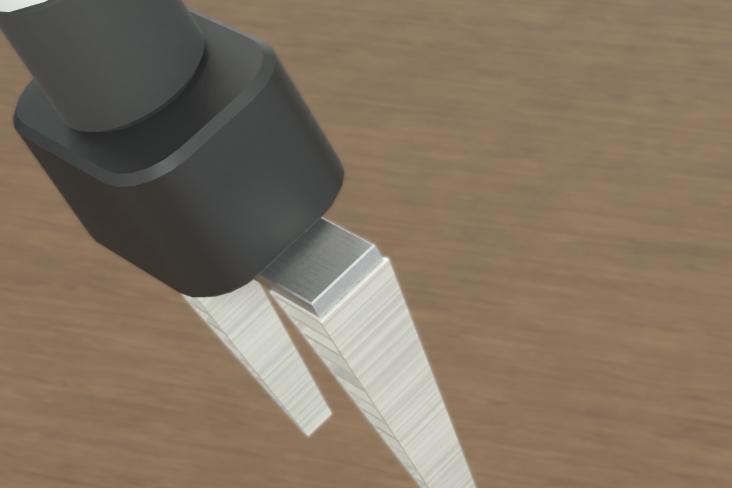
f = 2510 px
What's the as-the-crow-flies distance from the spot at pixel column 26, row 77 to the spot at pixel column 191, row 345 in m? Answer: 0.714 meters
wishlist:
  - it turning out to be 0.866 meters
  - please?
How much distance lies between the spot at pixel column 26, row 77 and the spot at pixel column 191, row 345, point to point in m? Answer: 0.714 meters
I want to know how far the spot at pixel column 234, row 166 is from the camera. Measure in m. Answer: 0.651 meters
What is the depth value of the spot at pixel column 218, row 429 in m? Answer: 2.574 meters
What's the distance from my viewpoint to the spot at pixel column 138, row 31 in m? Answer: 0.643 meters
